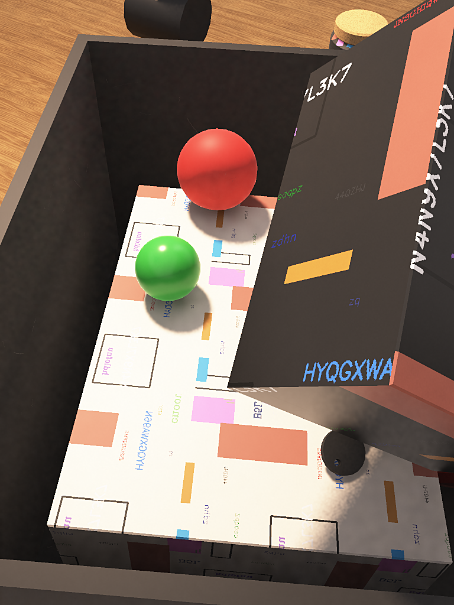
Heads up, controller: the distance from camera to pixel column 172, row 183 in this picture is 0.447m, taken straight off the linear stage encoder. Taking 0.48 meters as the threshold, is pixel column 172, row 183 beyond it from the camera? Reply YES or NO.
NO
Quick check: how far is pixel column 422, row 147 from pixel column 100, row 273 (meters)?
0.305 meters
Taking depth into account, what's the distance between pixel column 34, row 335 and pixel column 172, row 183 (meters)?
0.181 meters
